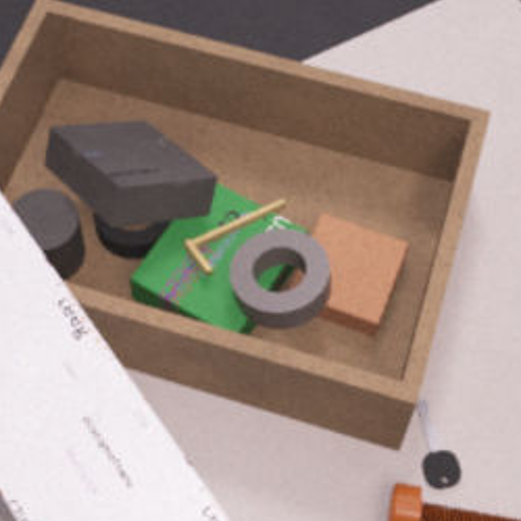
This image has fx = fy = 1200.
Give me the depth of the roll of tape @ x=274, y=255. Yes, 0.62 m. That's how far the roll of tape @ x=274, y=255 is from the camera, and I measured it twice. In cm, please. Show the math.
Distance from the camera = 62.0 cm (your figure)
Answer: 62.0 cm
